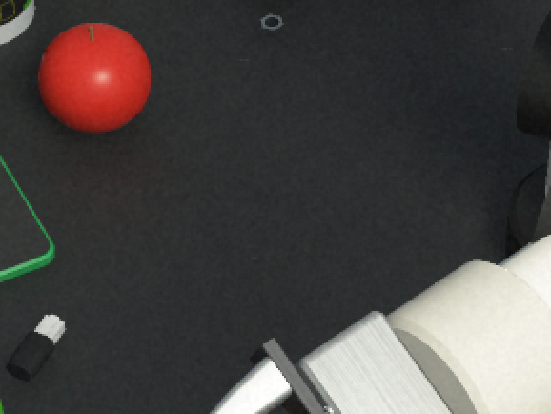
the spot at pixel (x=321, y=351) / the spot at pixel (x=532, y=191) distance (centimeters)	50.6
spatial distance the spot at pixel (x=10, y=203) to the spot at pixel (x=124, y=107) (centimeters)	8.7
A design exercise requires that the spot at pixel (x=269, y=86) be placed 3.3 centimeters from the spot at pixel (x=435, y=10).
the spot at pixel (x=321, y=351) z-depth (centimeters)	89.7
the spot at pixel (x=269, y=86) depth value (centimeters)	149.2
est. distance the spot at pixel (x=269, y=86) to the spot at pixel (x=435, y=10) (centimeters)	12.4
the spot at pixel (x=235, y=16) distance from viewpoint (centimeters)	153.5
